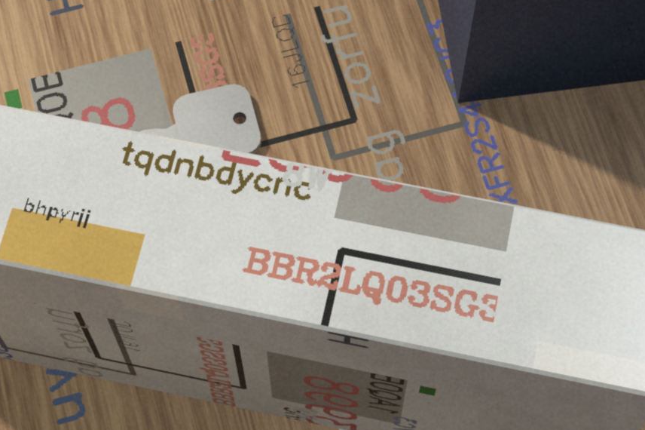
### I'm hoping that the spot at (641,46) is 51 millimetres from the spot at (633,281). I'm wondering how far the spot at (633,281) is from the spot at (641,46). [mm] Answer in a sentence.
The segment joining the spot at (641,46) and the spot at (633,281) has a length of 115 millimetres.

